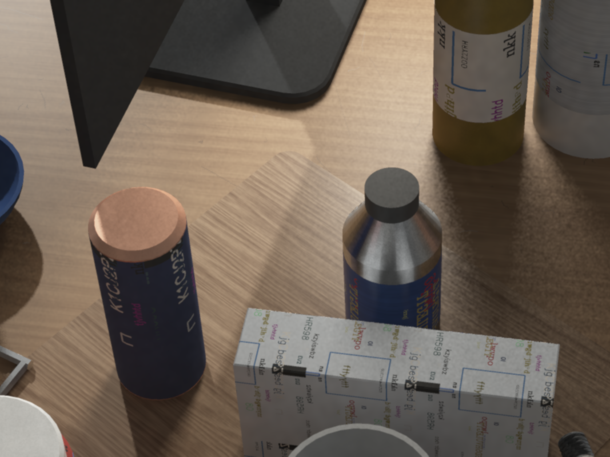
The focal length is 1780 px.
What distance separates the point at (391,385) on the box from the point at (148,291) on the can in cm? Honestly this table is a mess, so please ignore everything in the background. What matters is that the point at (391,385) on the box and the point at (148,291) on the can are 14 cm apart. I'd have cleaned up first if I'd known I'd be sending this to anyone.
I'll go with the given 14 cm.
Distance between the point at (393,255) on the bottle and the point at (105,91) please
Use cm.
I get 19.1 cm.
